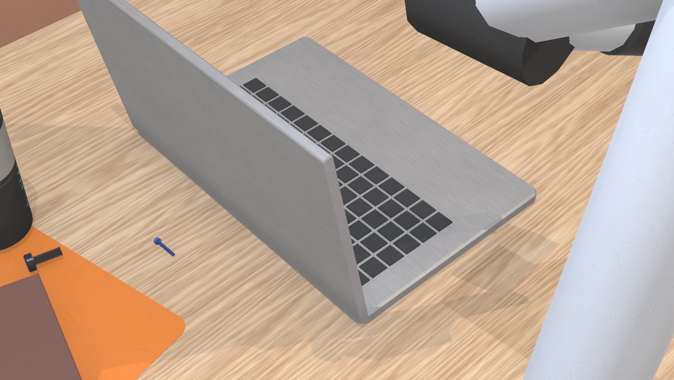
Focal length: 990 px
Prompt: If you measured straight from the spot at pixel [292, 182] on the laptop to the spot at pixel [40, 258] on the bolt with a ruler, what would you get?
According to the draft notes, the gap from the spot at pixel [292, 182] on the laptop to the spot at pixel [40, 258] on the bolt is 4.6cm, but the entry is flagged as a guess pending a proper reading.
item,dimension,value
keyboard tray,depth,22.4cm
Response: Straight line: 25.4cm.

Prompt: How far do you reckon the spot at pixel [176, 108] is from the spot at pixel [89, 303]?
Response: I'd say 16.8cm.

